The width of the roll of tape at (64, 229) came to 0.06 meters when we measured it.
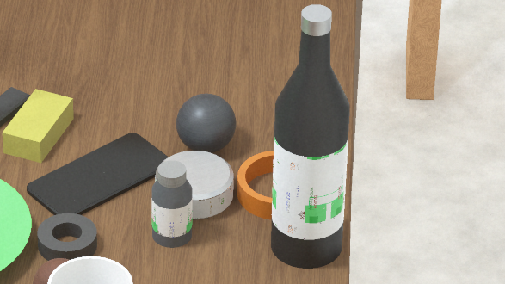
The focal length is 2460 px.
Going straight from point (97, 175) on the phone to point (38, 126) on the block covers 0.09 meters.
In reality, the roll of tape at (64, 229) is 0.06 meters wide.
